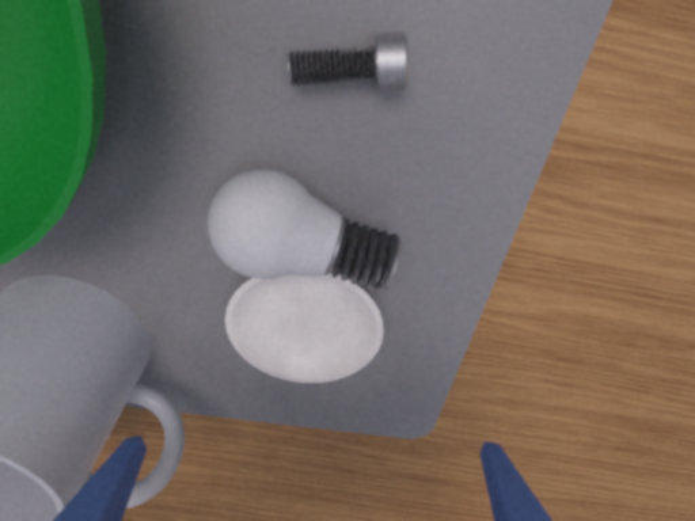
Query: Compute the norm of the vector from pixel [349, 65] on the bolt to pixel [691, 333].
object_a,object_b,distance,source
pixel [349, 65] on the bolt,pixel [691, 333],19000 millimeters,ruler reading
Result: I think there's been a mix-up: it looks like 223 millimeters, not 19000 millimeters.
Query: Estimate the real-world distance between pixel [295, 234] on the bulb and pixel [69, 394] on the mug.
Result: Looks like 121 millimeters.
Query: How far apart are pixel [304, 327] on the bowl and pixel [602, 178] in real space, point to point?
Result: ~153 millimeters
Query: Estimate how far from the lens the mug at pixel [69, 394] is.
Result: Approximately 191 millimeters.
